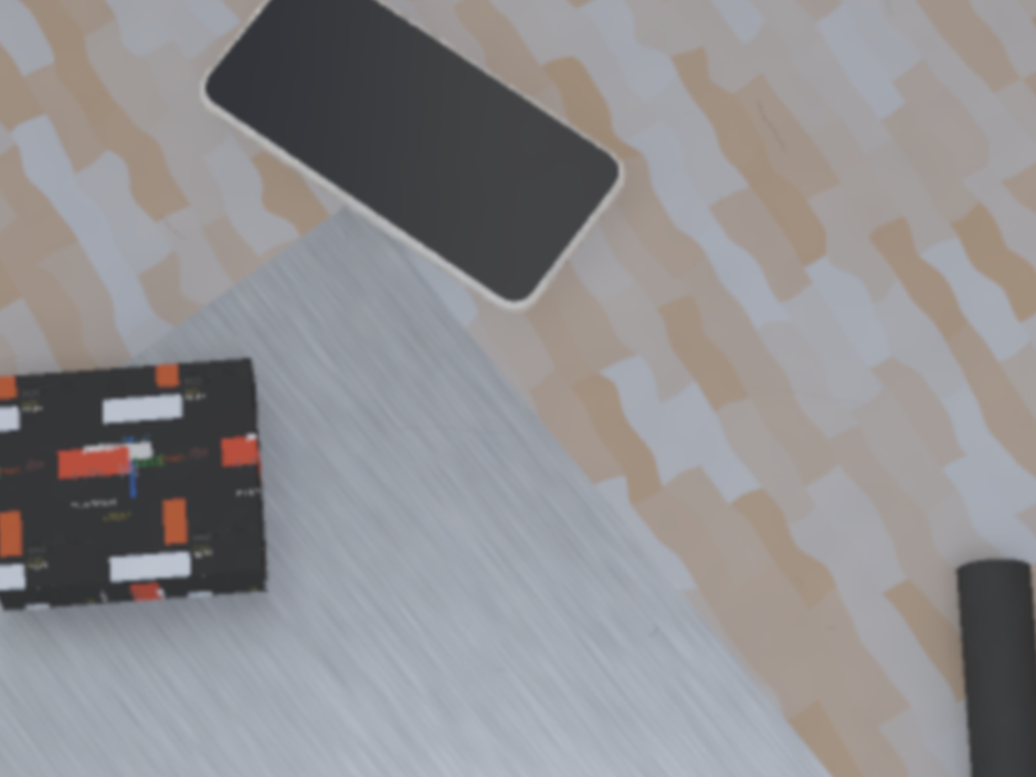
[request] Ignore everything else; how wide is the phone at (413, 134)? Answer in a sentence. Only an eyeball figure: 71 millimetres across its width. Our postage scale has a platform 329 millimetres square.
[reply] The width of the phone at (413, 134) is 69 millimetres.
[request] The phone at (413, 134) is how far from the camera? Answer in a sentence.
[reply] The z-distance from the camera to the phone at (413, 134) is 1251 millimetres.
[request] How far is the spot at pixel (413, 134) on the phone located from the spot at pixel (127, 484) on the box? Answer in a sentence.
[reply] The direct distance between the spot at pixel (413, 134) on the phone and the spot at pixel (127, 484) on the box works out to 165 millimetres.
